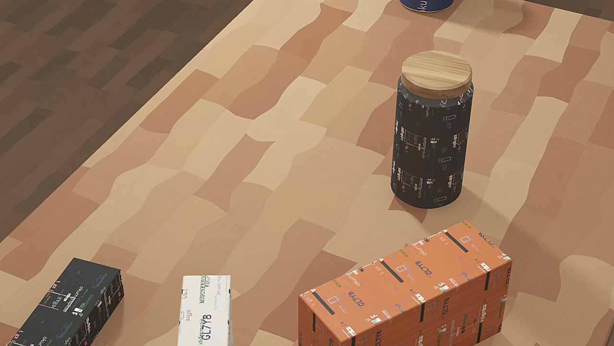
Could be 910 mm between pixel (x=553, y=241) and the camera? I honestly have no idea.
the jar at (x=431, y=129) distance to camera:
1098 mm.
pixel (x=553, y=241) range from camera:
1130 mm.
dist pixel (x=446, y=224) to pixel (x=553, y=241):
108 mm.
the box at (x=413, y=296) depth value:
941 mm.
